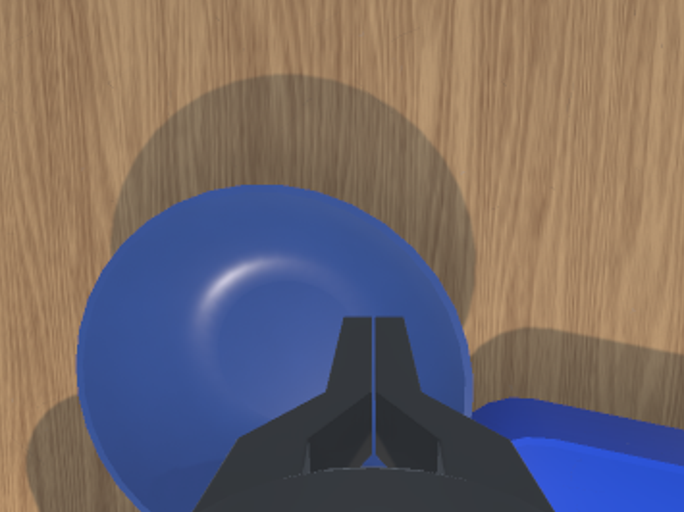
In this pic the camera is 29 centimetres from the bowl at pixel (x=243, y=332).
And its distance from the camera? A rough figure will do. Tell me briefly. Depth: 29 centimetres.
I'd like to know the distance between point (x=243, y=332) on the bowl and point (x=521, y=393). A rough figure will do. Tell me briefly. I get 15 centimetres.
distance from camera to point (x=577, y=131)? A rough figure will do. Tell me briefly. 25 centimetres from the camera.
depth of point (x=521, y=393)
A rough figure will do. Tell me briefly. Depth: 28 centimetres.
